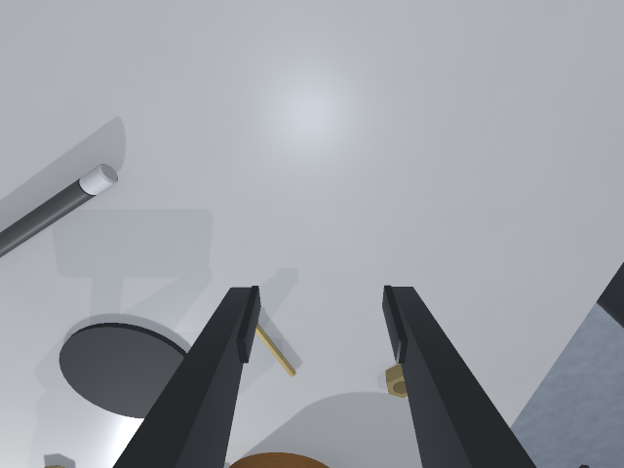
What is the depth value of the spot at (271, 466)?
approximately 0.275 m
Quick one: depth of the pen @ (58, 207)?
approximately 0.167 m
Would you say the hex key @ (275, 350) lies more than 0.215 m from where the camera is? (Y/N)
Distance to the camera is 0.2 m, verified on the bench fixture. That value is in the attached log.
N
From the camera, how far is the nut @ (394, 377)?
approximately 0.202 m
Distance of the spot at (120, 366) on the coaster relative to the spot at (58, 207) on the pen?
approximately 0.112 m
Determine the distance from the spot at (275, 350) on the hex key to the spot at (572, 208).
approximately 0.169 m
